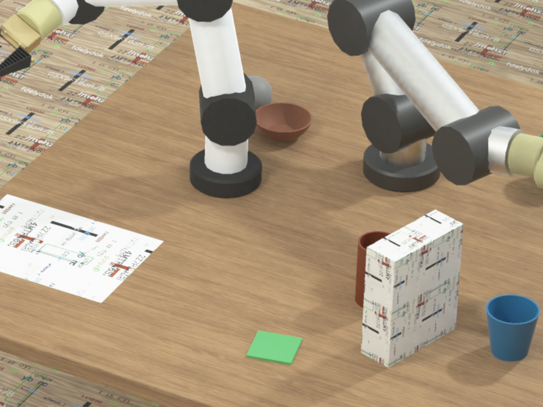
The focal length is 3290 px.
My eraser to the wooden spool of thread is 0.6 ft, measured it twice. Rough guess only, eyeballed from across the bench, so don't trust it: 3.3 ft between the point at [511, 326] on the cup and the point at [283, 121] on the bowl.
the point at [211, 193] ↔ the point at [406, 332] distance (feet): 1.8
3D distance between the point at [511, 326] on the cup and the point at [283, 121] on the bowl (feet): 2.6
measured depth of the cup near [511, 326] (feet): 16.7
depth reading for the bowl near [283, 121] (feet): 18.8
